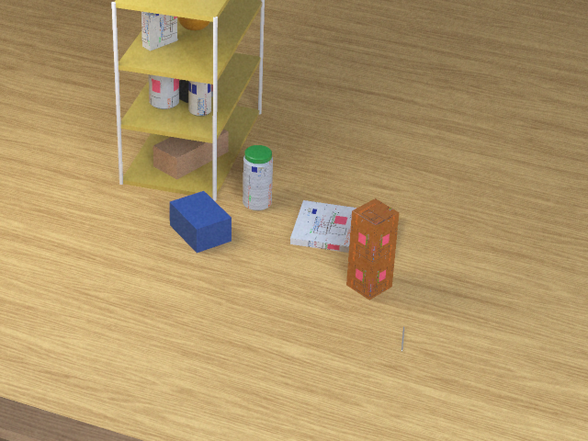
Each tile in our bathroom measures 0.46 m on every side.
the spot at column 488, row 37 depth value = 4.03 m
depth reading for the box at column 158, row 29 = 3.2 m
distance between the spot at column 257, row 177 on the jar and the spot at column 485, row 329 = 0.65 m
